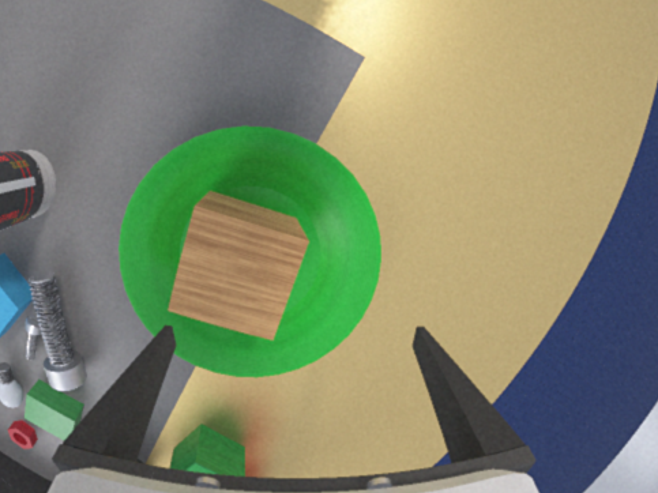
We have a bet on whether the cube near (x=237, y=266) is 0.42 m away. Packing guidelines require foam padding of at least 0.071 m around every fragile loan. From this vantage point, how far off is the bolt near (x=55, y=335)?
0.183 m, roughly.
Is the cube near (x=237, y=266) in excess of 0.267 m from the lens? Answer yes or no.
no
